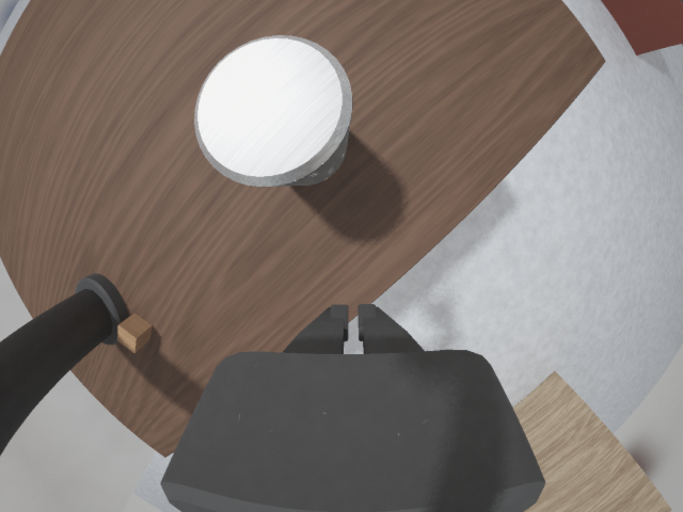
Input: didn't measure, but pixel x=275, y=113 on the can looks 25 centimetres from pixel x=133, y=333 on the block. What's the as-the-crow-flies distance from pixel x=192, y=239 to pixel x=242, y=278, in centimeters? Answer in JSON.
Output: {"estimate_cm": 6.1}
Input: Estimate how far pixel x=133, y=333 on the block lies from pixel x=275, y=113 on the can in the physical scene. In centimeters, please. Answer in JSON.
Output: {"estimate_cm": 27.2}
